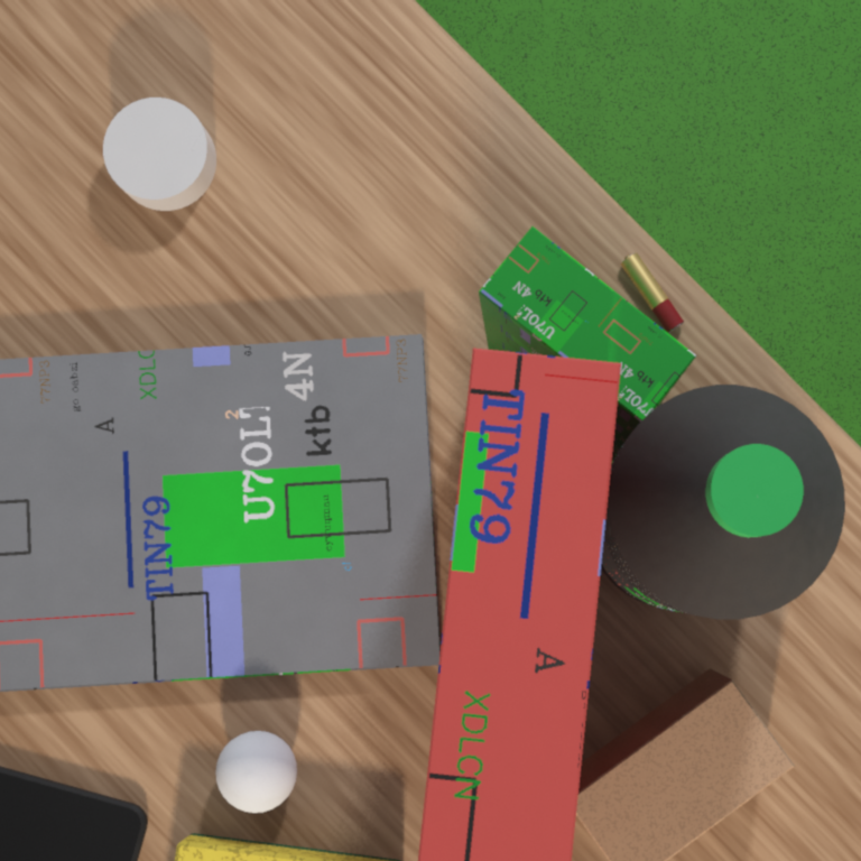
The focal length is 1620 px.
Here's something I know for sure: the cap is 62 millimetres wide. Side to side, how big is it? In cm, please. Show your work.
True span ≈ 6.2 cm, as given
So the width is 6.2 cm.
